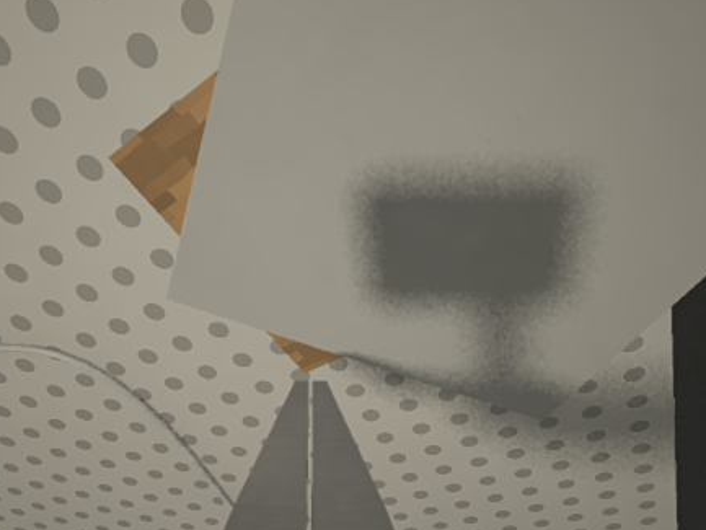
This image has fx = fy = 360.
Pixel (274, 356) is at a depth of 0.285 metres.
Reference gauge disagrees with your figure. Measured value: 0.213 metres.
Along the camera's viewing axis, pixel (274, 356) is 0.213 metres out.
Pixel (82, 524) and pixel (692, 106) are 0.472 metres apart.
